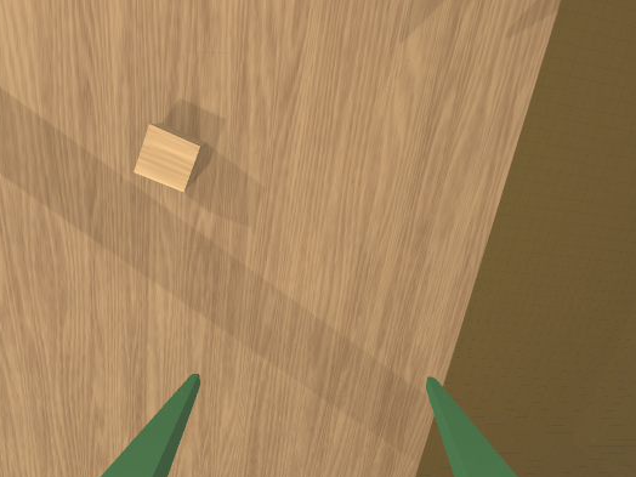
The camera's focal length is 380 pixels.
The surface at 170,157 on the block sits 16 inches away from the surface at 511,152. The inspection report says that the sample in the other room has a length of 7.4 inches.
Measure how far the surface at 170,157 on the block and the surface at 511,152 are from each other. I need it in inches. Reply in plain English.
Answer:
That's given as 16 inches.
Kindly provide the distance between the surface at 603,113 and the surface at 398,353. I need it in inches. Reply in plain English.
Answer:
It comes to 53.4 inches.
